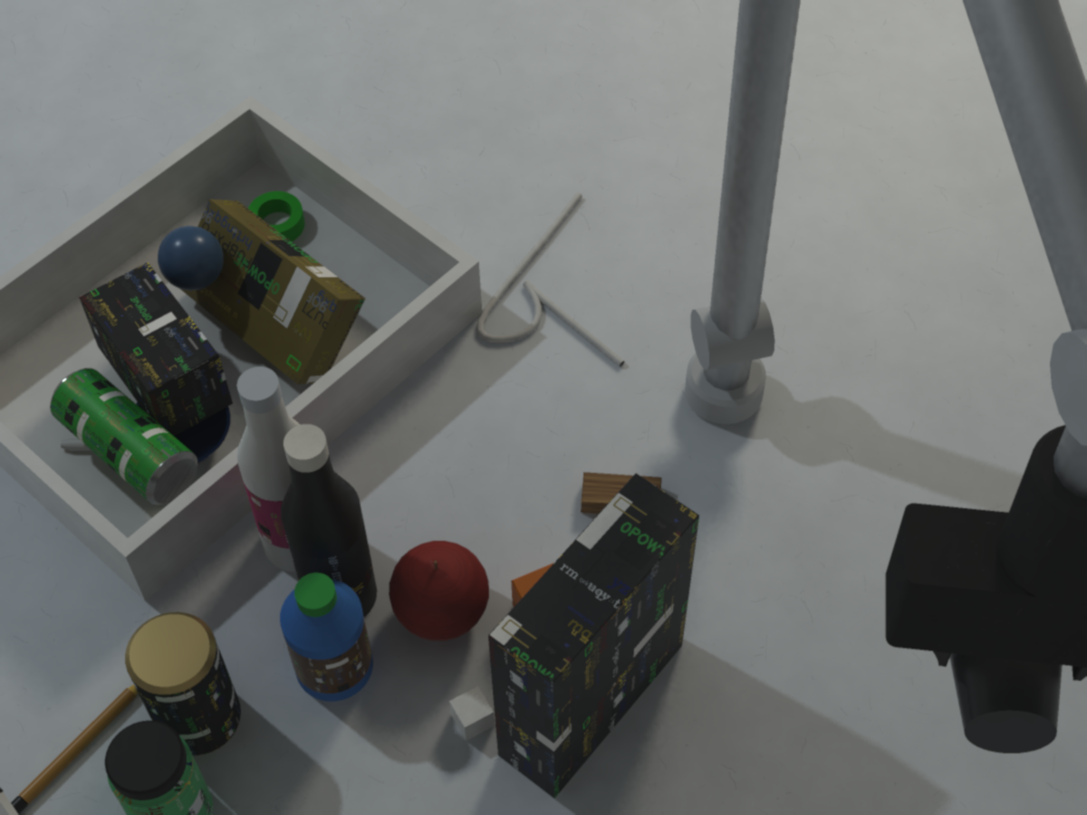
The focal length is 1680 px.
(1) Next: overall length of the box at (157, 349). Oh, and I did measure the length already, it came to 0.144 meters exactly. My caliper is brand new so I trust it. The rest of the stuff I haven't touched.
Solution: 0.144 meters
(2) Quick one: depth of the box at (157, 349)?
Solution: 1.398 meters
